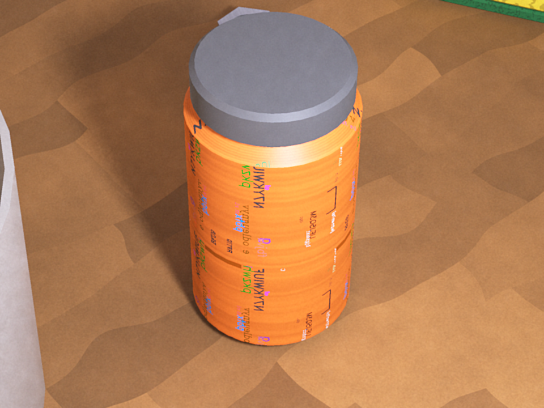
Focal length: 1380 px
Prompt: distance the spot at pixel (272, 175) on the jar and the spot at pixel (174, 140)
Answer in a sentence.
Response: They're about 6.3 in apart.

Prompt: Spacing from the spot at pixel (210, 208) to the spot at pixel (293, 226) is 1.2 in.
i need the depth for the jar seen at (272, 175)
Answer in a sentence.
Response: That's 18.4 in.

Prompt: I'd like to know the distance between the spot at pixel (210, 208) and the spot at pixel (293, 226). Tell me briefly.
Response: 1.2 in

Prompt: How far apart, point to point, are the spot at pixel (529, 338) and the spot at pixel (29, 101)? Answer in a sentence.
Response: It comes to 10 in.

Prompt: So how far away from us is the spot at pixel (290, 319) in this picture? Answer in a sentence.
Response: The depth is 20.6 in.

